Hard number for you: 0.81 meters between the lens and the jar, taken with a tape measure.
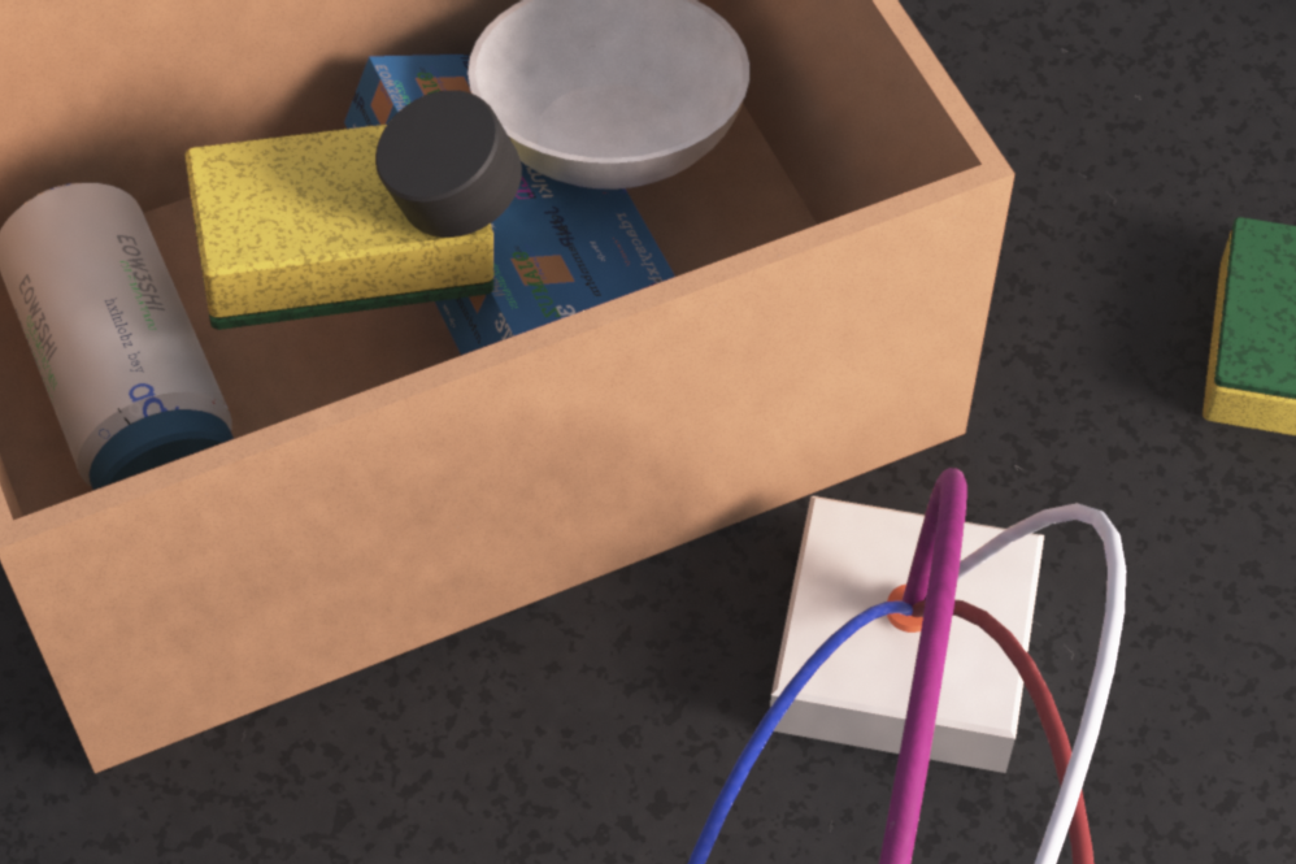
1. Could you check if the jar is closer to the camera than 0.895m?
yes
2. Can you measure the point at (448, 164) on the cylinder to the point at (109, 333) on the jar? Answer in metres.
0.131m
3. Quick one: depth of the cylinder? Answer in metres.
0.764m
